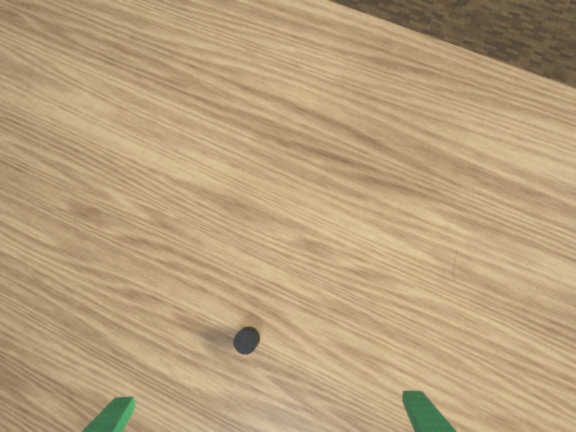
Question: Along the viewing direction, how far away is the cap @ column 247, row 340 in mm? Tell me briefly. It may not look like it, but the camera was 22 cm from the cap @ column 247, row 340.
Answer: Based on your figure, 220 mm.

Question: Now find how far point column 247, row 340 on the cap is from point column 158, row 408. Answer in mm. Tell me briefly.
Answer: I get 77 mm.

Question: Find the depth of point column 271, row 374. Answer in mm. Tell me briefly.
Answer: 228 mm from the camera.

